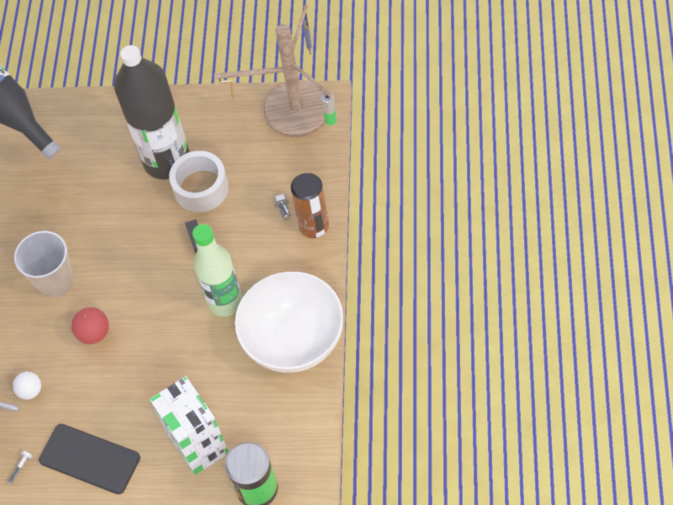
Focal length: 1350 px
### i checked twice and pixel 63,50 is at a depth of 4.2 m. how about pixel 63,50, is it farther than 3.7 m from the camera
Yep

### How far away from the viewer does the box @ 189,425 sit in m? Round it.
2.5 m

